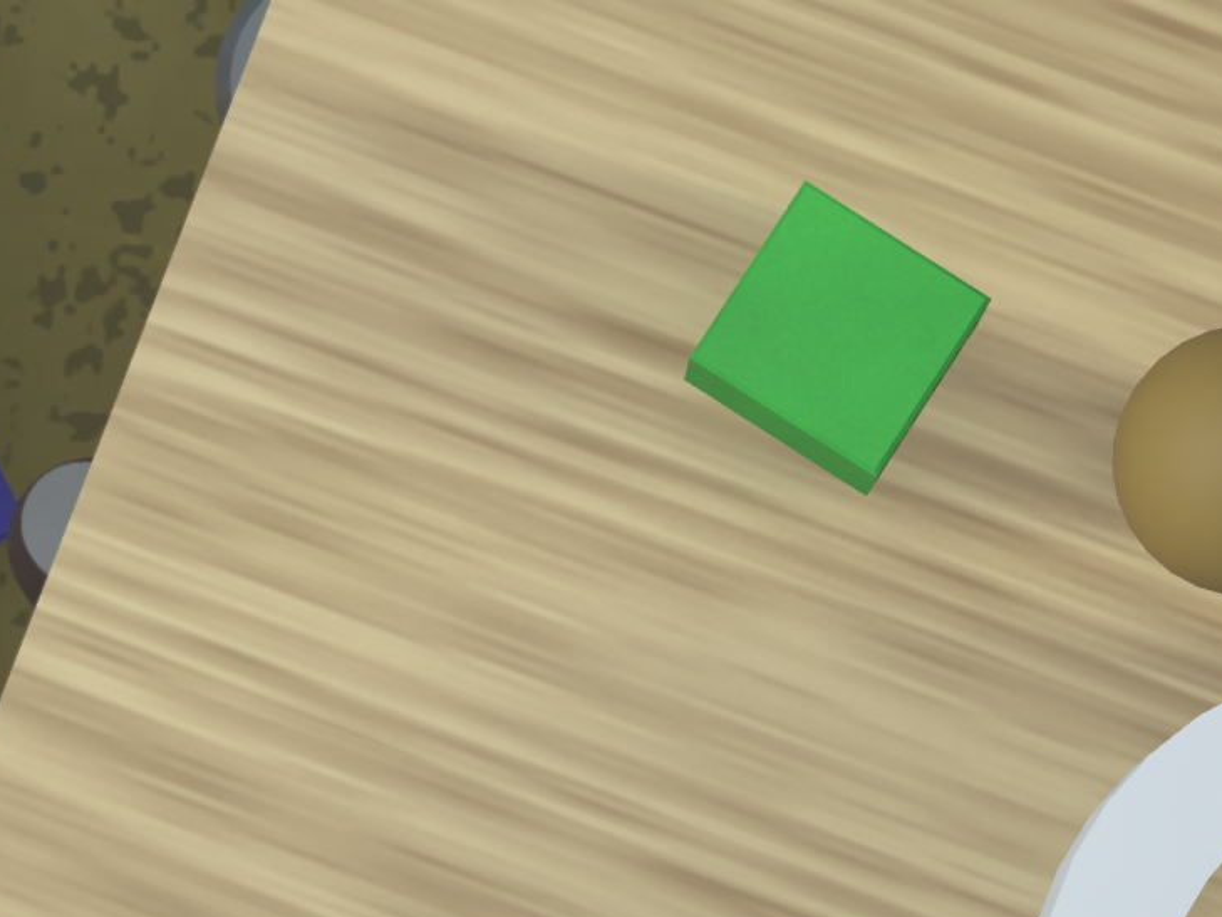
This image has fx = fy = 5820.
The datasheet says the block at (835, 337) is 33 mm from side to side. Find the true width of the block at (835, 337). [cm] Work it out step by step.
Real span = 3.3 cm (from the question)
No estimate is needed, so the answer is 3.3 cm.
